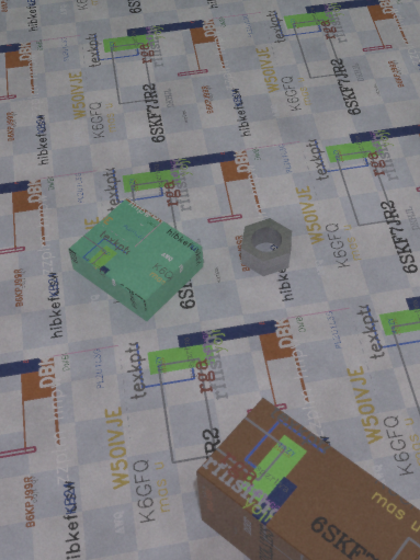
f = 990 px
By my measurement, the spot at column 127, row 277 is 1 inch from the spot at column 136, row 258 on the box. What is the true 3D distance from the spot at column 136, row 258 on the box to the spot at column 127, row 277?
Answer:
1 inch
